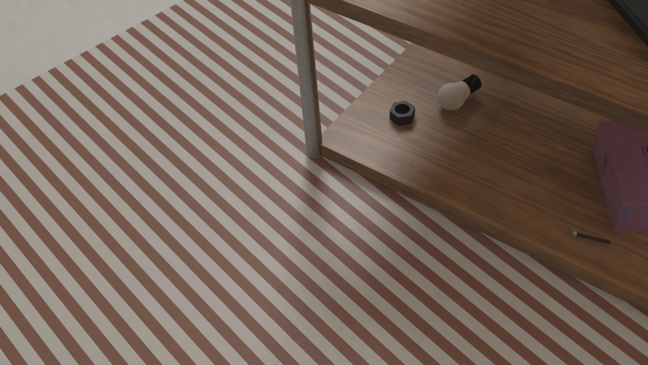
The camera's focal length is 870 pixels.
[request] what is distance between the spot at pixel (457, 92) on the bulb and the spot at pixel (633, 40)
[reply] 165 millimeters.
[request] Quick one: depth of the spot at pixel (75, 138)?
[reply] 643 millimeters.
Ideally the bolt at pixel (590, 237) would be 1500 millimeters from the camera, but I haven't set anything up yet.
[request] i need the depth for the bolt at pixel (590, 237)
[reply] 531 millimeters.
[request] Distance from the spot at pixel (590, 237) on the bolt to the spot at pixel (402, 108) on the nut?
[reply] 164 millimeters.
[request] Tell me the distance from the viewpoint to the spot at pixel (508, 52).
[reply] 457 millimeters.
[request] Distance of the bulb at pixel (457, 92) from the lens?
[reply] 607 millimeters.
